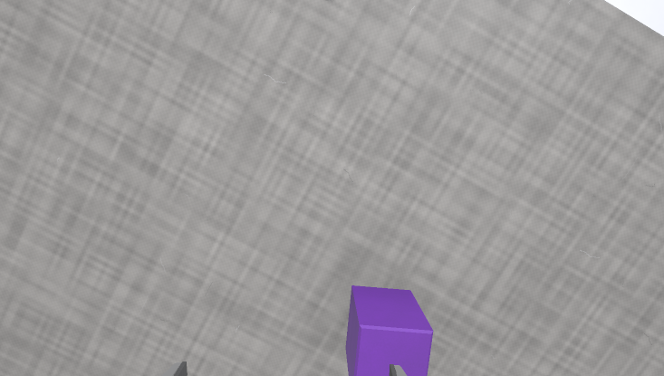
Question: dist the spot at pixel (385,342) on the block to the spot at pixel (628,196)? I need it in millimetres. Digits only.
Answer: 172

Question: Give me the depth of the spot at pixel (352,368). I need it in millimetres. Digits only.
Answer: 201

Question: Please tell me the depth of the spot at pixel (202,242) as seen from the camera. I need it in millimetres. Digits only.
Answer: 236

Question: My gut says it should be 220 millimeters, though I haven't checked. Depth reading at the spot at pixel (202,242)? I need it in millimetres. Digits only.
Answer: 236

